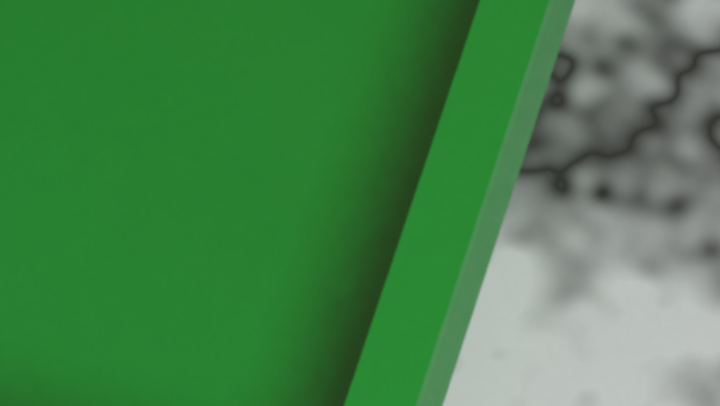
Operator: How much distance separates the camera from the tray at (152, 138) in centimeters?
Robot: about 69.1 centimetres
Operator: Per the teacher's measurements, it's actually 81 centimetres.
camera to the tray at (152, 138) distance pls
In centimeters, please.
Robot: 81 centimetres
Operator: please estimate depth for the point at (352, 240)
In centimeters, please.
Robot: about 80.3 centimetres
